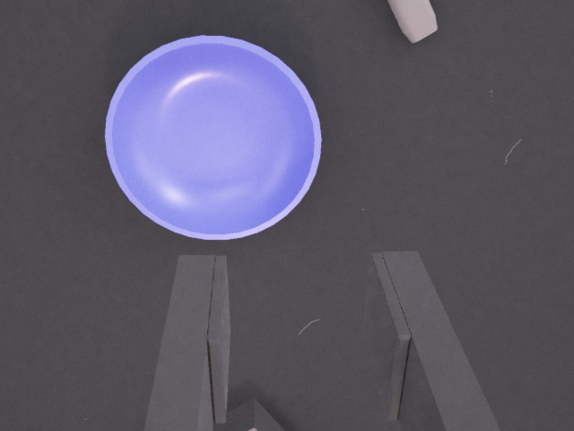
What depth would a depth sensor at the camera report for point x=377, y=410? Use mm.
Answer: 369
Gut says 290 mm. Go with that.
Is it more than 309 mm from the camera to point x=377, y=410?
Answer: yes
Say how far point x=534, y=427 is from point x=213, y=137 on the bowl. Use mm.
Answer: 287
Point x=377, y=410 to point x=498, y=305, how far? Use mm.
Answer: 103
